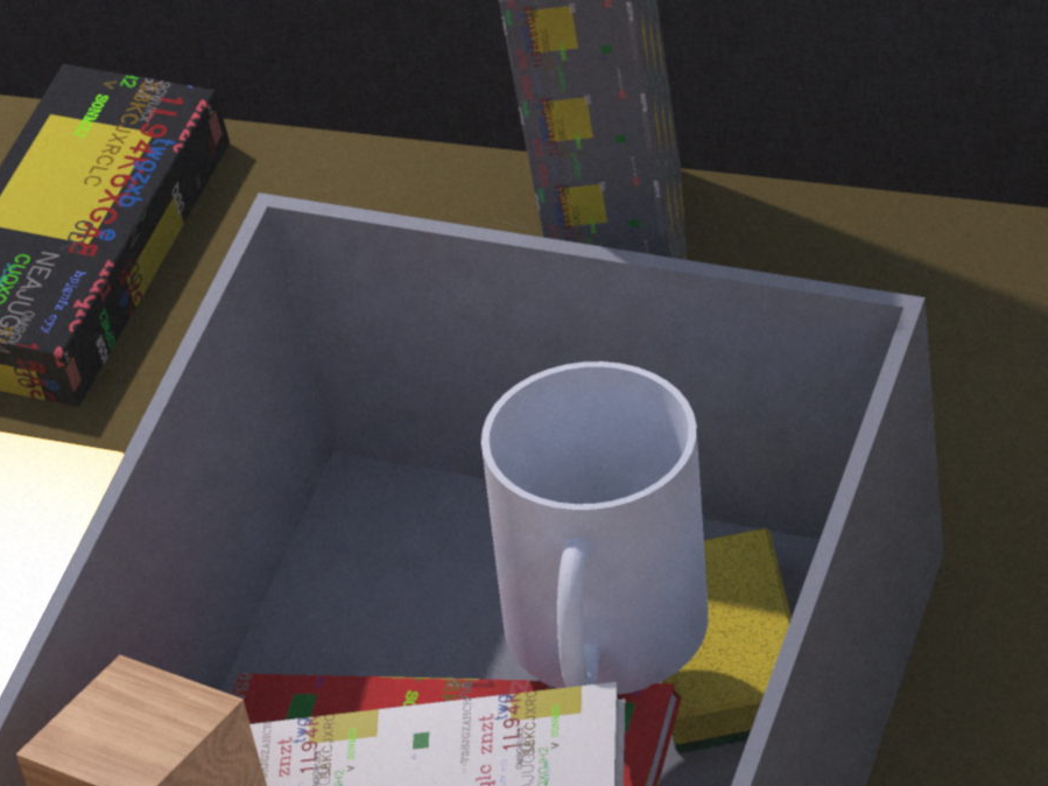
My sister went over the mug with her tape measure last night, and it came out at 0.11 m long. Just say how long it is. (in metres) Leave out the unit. 0.11
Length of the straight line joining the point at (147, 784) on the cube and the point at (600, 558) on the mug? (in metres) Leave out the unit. 0.17
